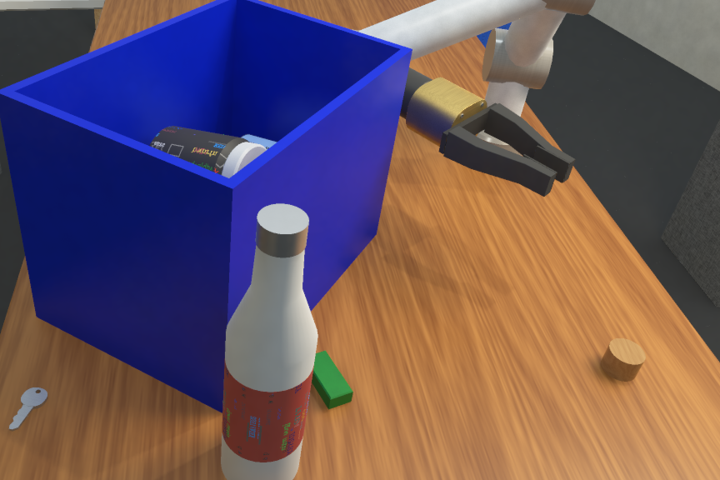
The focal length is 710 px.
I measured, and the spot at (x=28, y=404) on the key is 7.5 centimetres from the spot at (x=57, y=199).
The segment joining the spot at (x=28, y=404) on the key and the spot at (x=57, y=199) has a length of 7.5 centimetres.
